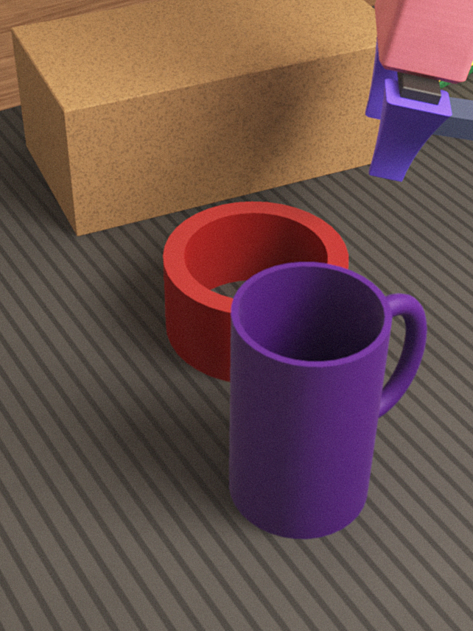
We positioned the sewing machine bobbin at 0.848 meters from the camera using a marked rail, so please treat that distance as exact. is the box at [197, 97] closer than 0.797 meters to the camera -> yes
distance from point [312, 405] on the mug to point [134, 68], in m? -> 0.291 meters or so.
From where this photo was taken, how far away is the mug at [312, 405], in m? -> Looks like 0.44 meters.
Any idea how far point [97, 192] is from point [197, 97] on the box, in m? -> About 0.082 meters, straight-line.
